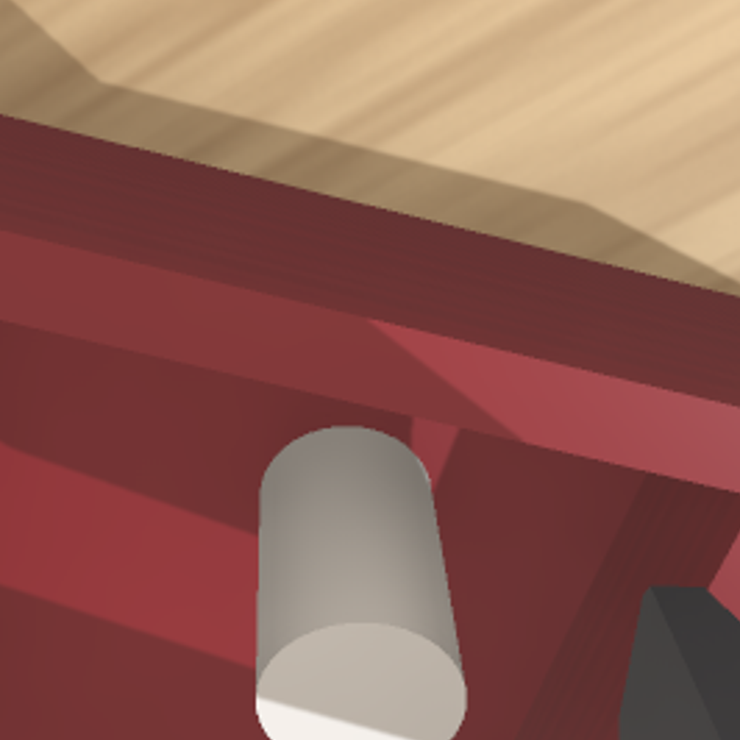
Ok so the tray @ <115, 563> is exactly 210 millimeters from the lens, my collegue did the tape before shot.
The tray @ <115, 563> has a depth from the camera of 210 millimeters.
